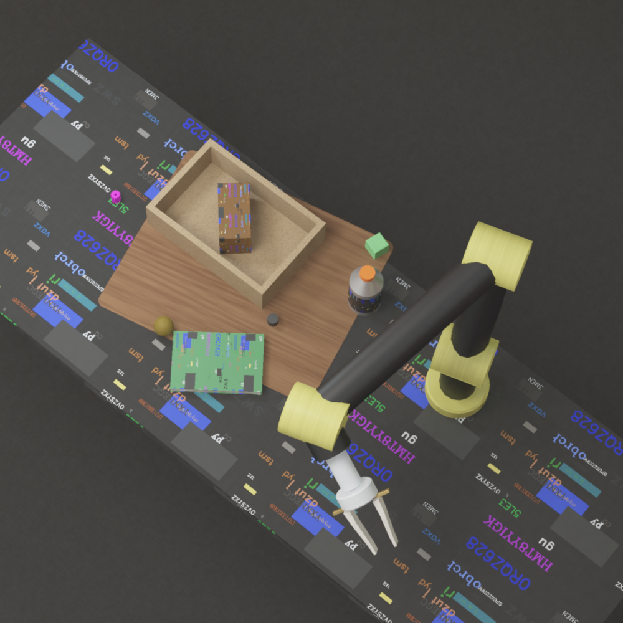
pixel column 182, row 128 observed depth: 420 cm
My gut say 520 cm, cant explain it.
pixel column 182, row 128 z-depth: 420 cm
